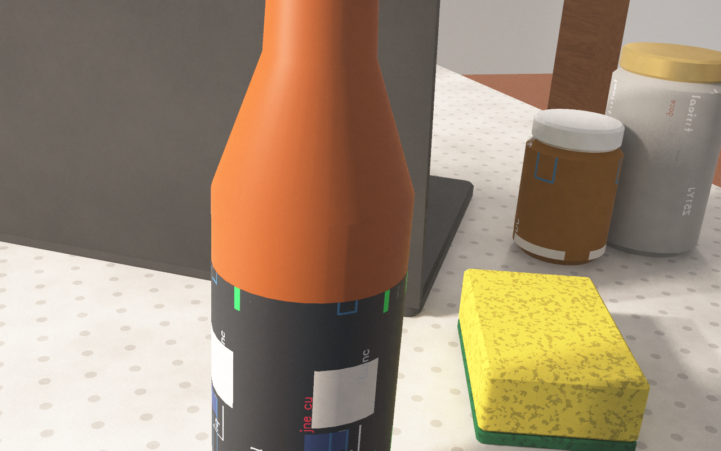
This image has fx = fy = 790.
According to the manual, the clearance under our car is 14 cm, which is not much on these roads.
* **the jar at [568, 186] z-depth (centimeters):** 51.3
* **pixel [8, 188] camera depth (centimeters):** 48.5
